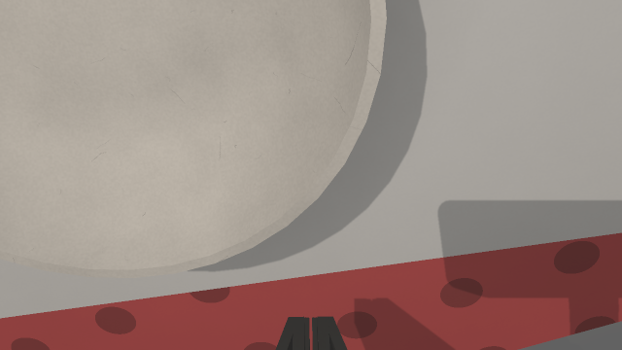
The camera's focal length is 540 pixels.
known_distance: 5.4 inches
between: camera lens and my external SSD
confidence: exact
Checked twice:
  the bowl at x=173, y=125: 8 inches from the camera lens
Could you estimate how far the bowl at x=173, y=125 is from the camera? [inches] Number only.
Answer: 8
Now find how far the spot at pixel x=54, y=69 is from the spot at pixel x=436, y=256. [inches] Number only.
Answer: 6.9
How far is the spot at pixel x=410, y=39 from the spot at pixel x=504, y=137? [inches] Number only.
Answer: 2.3
